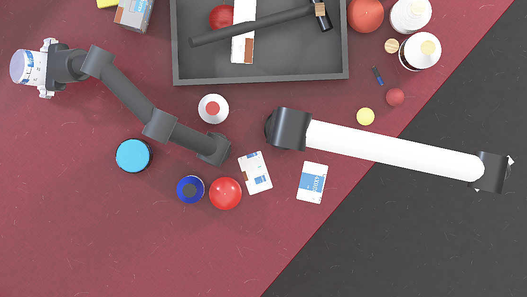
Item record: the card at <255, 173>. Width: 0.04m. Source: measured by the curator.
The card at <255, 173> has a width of 0.04m.
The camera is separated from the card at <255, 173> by 3.11m.
